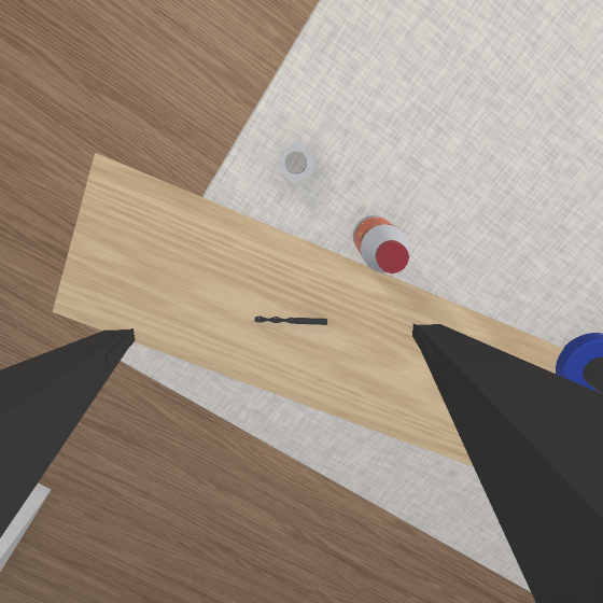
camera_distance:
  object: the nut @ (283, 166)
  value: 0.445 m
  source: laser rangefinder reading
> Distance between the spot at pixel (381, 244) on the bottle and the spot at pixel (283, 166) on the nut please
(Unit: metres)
0.135 m
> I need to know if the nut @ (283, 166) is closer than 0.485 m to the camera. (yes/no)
yes
